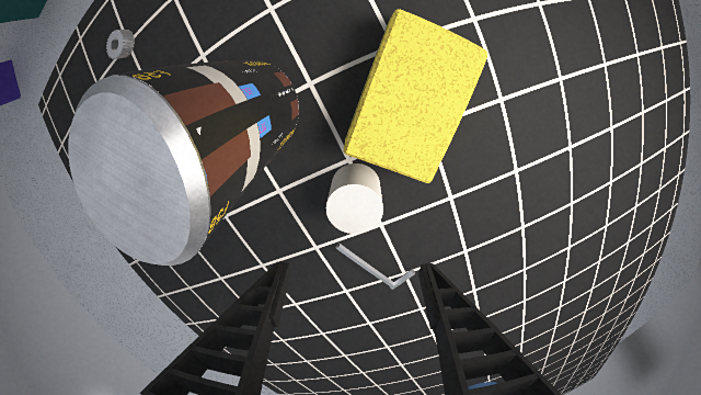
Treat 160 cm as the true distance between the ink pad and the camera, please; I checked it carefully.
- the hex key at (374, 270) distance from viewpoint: 22.4 cm.
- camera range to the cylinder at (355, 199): 15.9 cm.
